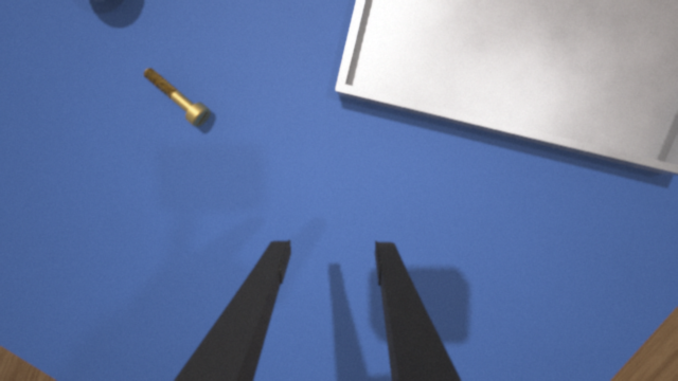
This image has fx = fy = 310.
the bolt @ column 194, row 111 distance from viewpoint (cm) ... 19.5
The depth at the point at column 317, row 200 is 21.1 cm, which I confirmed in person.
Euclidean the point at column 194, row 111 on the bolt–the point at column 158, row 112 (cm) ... 3.8
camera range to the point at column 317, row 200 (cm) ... 21.1
